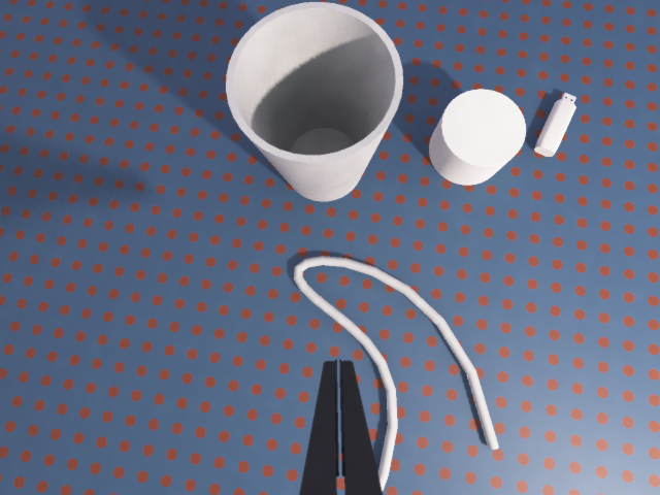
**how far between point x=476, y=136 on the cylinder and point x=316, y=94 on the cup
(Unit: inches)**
3.6

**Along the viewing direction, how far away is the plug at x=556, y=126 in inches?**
8.7

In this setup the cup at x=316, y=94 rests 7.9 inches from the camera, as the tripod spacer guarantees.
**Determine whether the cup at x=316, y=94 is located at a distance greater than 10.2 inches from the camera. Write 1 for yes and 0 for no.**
0

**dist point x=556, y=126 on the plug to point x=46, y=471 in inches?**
13.9

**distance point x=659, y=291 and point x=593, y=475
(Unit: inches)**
4.3

